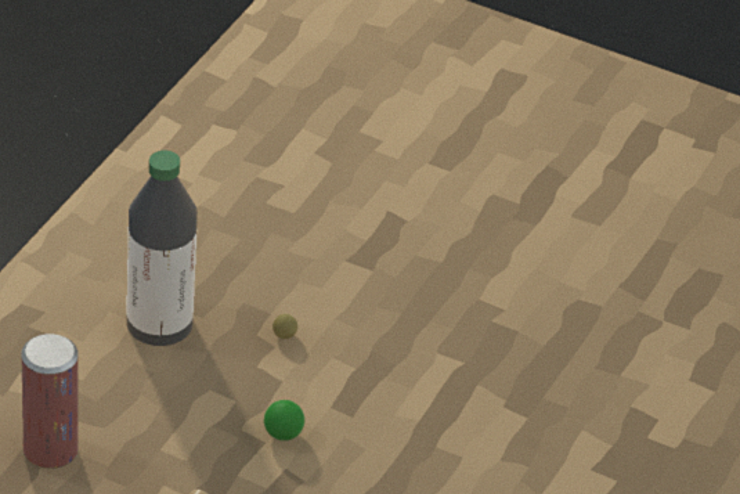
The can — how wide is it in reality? 5 centimetres
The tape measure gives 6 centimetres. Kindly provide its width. 6 centimetres
